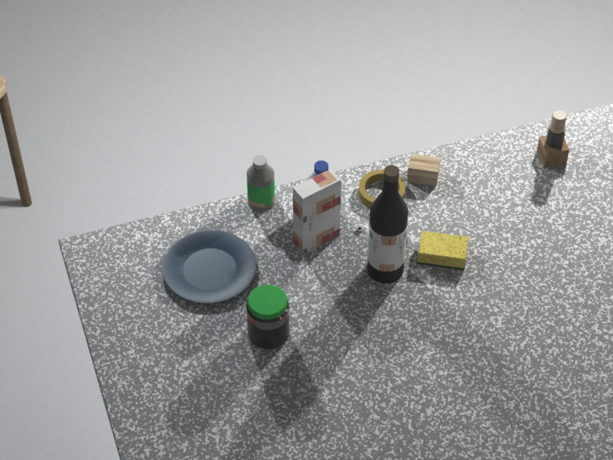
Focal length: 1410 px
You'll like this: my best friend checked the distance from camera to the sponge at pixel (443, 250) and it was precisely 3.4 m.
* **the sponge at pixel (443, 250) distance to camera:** 3.4 m
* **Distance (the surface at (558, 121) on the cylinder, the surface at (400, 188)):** 0.4 m
